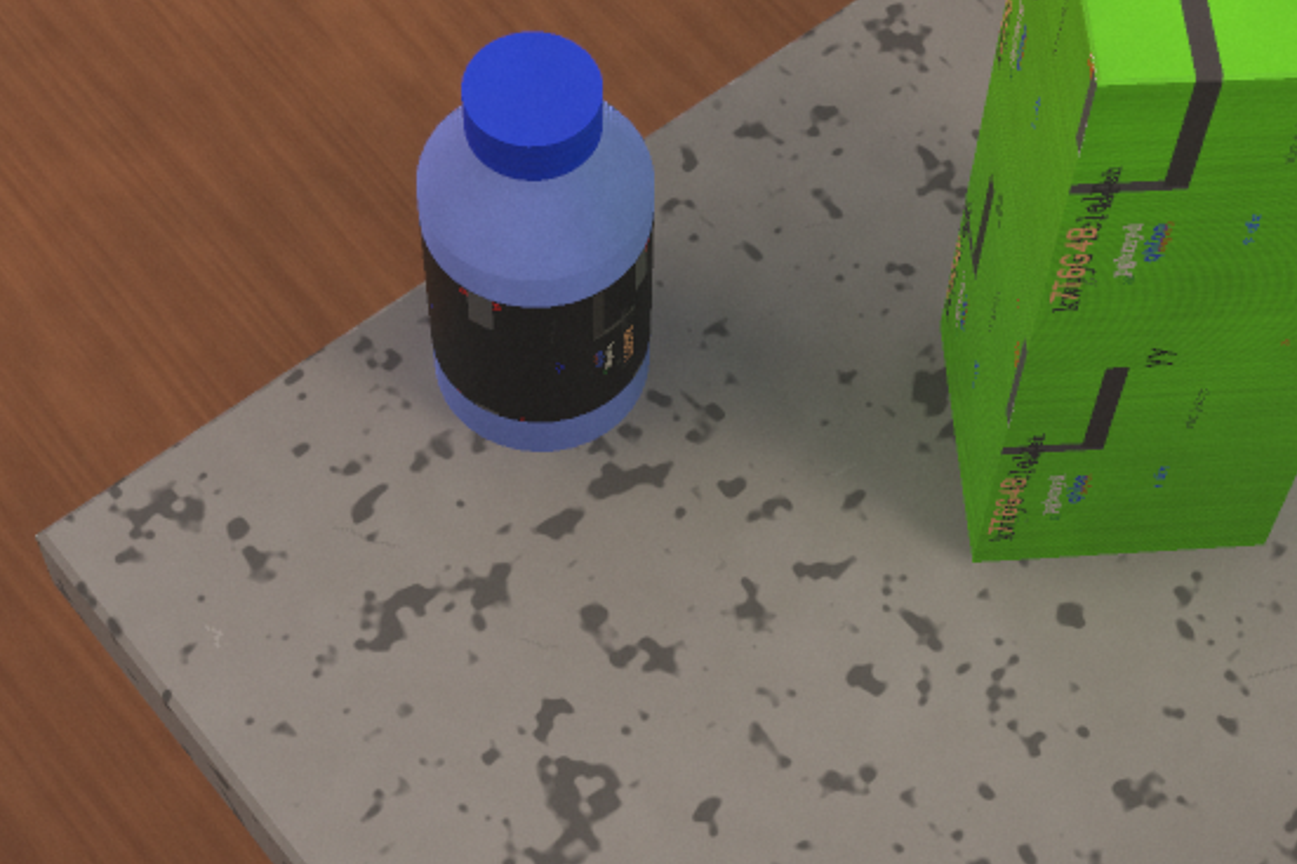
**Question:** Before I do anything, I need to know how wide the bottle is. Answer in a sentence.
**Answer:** The span of the bottle from edge to edge is 5.1 cm.

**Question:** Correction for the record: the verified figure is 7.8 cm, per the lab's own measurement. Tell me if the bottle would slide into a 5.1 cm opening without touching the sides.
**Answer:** No

